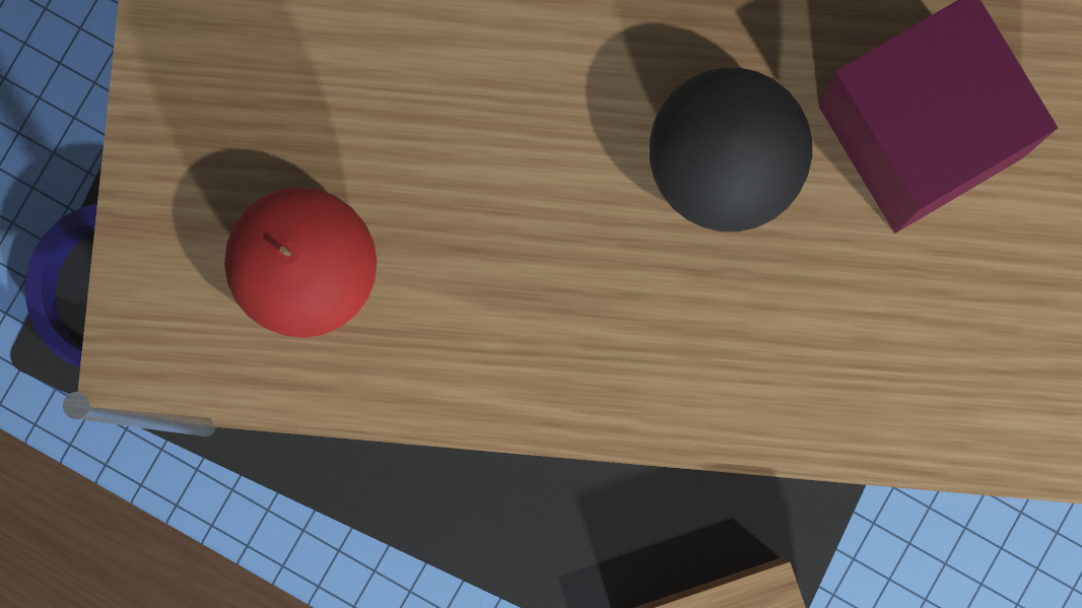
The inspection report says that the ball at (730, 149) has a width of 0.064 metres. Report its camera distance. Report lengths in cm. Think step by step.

Physical size ≈ 6.4 cm (your figure)
Edges: (650, 149), (811, 149)
Apparent size = 811 - 650 = 161 px
Focal length ≈ 1770 px
Depth = focal length × physical size / apparent size = 1770 × 6.4 / 161 = 70.4 cm
